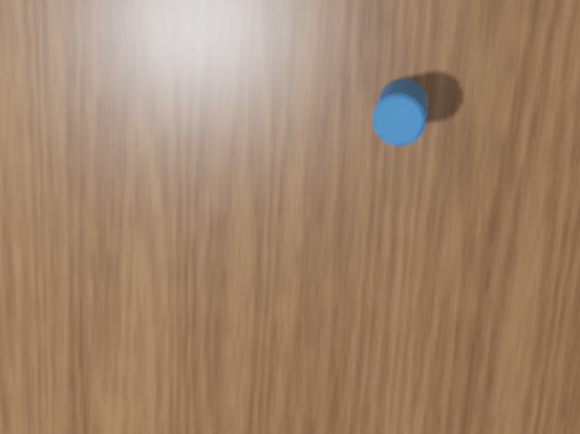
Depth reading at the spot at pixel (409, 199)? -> The spot at pixel (409, 199) has a depth from the camera of 15.9 inches.
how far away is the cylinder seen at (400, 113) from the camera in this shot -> The cylinder seen at (400, 113) is at a depth of 13.9 inches.
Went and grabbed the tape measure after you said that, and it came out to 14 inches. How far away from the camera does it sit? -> Along the camera's viewing axis, the cylinder seen at (400, 113) is 14 inches out.
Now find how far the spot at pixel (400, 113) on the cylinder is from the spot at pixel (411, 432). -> The straight-line distance between the spot at pixel (400, 113) on the cylinder and the spot at pixel (411, 432) is 7.2 inches.
